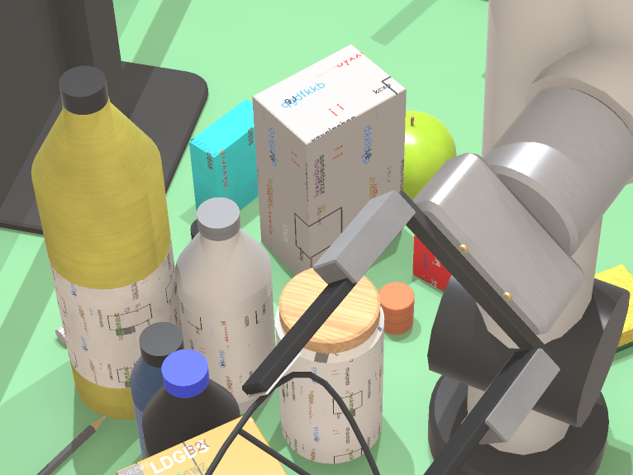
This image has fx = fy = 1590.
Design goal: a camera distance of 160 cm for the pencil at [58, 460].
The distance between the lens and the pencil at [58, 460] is 120 cm.
